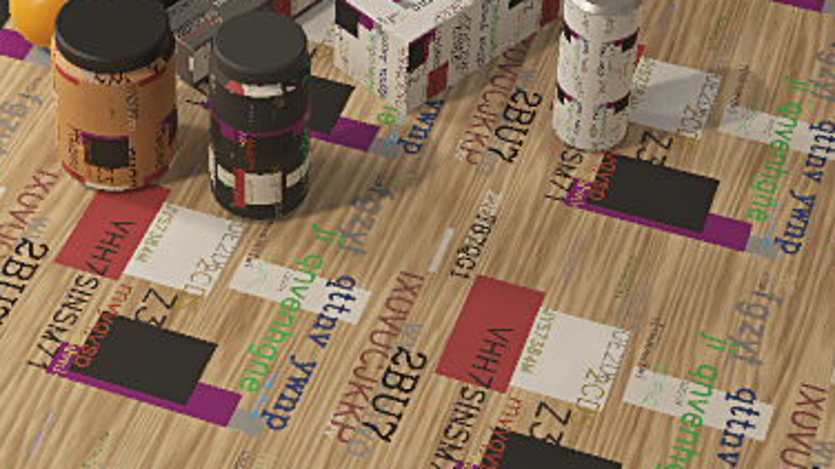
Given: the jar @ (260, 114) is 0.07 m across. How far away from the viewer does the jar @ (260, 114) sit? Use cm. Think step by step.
Real span = 7.0 cm, as given
Edges: (209, 115), (309, 115)
Span in pixels = 309 - 209 = 100 px
Focal length: about 2430 px
Distance from the camera = focal length * real span / span in pixels = 2430 * 7.0 / 100 = 170.1 cm
